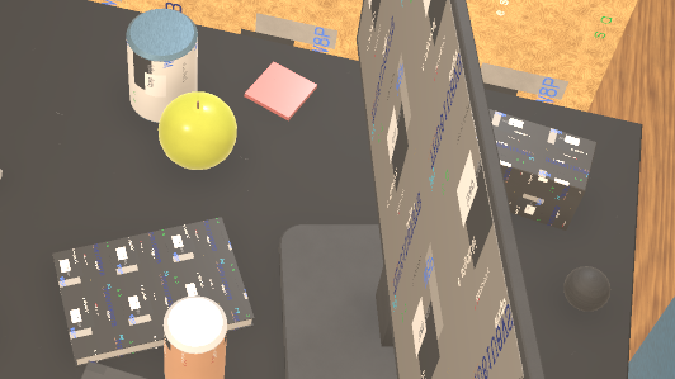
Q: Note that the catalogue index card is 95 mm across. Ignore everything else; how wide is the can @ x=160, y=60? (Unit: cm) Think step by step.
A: Depth ≈ 116.5 cm
Endpoints: (128, 65), (197, 65)
Size in the image = 197 - 128 = 69 px
Focal length ≈ 1120 px
True size = depth × size in the image / focal length = 116.5 × 69 / 1120 = 7.2 cm
